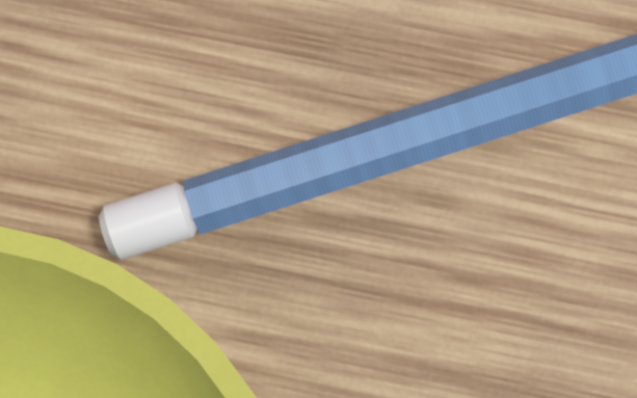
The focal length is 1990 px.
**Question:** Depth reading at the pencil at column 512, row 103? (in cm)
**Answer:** 25.5 cm

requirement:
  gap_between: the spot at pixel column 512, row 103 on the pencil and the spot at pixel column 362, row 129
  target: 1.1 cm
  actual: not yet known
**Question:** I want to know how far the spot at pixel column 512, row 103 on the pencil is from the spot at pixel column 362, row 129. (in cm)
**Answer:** 2 cm

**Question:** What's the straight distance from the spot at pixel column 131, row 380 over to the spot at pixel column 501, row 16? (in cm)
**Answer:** 6.8 cm

